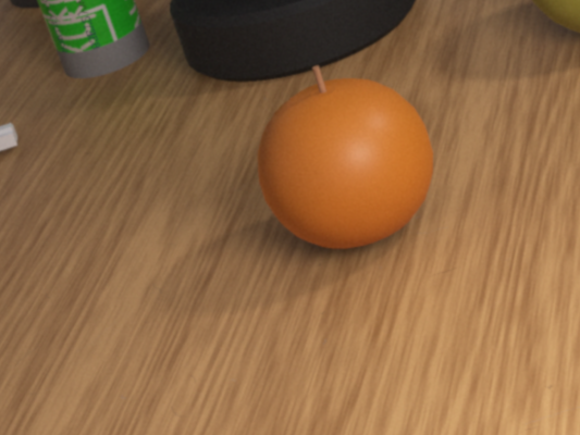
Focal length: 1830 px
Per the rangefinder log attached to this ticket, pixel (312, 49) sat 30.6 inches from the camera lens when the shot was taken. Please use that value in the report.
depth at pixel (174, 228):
27.1 inches
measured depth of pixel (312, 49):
30.6 inches
